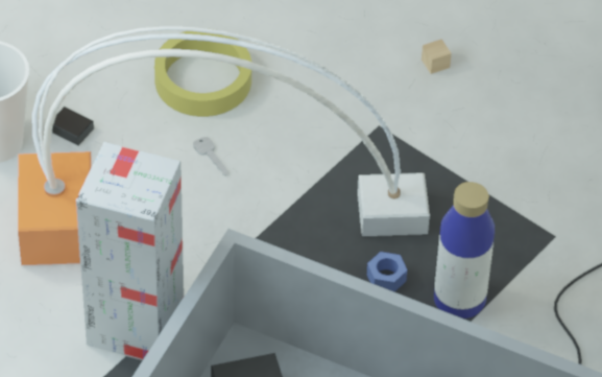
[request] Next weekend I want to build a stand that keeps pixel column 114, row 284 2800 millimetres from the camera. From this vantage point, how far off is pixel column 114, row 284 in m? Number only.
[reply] 2.28
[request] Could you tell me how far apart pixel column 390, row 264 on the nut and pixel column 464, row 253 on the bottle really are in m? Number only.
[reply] 0.12
